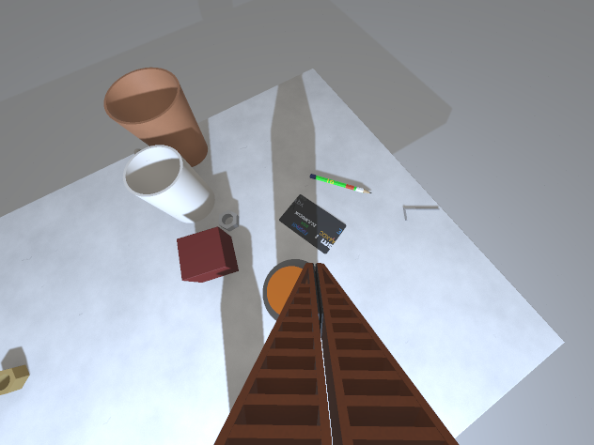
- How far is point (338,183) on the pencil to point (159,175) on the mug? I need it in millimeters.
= 254
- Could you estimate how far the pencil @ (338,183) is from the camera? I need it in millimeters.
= 323
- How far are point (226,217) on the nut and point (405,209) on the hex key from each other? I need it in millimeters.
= 265
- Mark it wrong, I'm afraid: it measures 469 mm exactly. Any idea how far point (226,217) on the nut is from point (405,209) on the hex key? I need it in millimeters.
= 469
